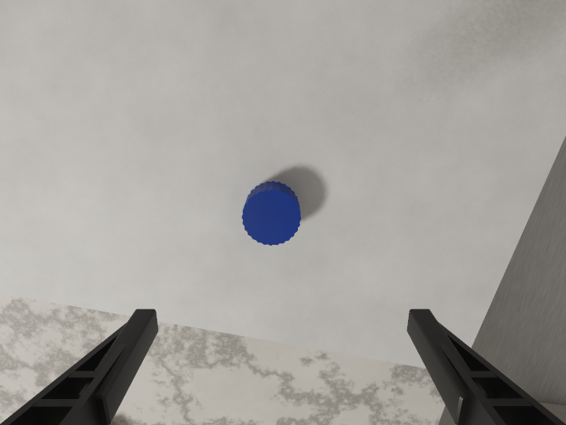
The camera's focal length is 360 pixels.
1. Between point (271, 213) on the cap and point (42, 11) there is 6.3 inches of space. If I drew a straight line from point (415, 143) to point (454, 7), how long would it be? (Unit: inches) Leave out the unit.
2.8
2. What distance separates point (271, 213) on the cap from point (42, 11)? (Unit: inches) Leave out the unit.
6.3
